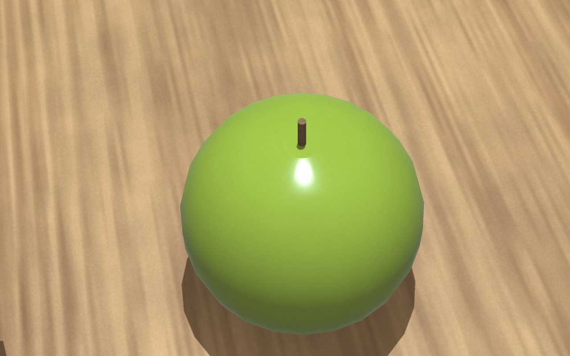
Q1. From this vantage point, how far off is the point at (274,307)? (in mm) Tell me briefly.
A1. The depth of the point at (274,307) is 295mm.

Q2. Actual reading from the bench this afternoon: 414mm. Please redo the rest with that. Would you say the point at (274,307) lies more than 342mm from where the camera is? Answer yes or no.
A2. Yes

